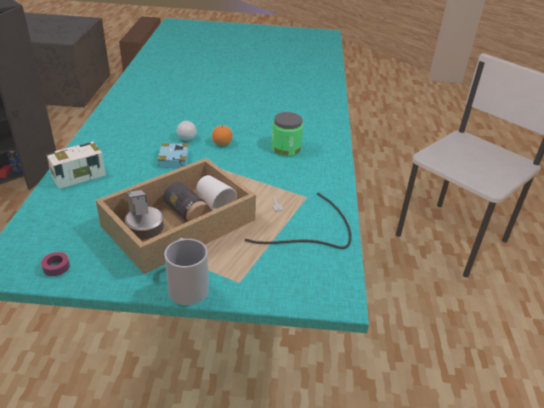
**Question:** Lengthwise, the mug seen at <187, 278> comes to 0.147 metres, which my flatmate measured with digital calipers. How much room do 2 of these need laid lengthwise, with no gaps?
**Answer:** 0.294 metres

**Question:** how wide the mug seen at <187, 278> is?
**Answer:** 0.088 metres

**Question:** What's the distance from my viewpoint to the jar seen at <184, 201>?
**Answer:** 1.38 metres

